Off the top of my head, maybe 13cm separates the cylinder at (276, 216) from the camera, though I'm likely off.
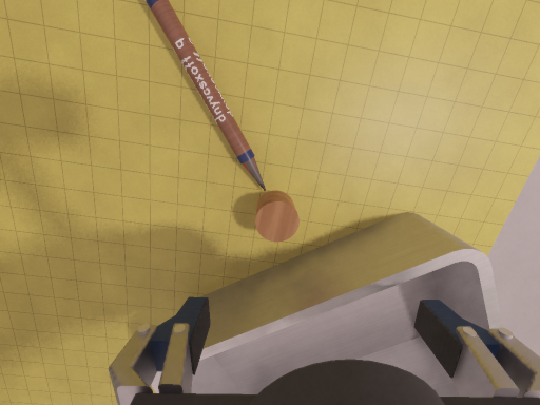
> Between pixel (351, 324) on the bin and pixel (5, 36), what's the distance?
Estimated: 32cm.
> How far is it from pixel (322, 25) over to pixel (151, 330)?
They're about 18.5cm apart.
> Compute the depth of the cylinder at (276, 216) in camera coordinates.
I'd estimate 15.2cm.
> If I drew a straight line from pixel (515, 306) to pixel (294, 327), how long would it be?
Straight line: 189.1cm.
